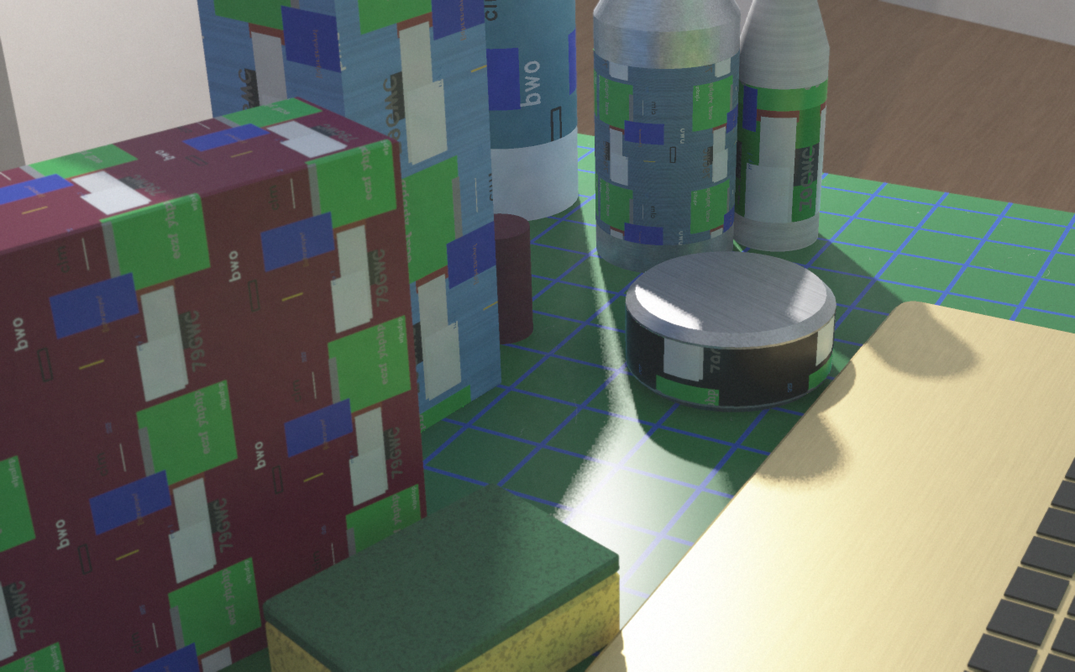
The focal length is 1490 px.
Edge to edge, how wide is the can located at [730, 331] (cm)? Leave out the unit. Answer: 8.2
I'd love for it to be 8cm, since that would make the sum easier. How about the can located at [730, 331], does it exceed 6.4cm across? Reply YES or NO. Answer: YES.
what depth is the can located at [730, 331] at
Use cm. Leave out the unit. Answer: 57.3
